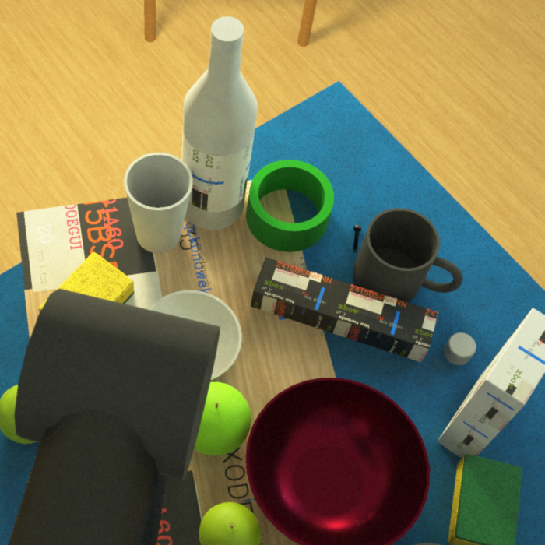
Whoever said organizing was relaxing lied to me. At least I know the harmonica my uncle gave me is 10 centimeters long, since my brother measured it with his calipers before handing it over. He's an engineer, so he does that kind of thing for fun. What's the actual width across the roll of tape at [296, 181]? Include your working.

Distance from the camera ≈ 110.4 cm
Edges: (248, 197), (330, 214)
Apparent size = √((330 - 248)² + (214 - 197)²) = 84 px
Focal length ≈ 980 px
Actual size = distance from the camera · apparent size / focal length = 110.4 · 84 / 980 = 9.5 cm
